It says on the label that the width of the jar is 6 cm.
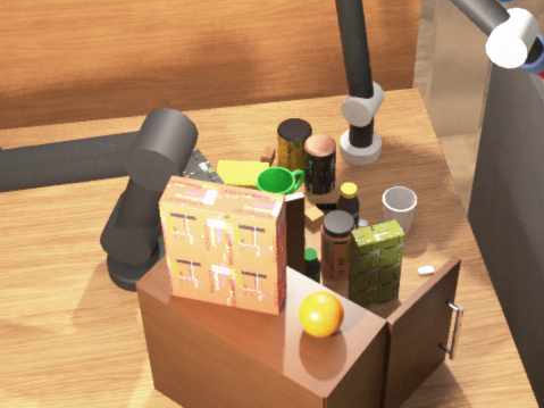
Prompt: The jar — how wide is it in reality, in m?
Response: 0.06 m

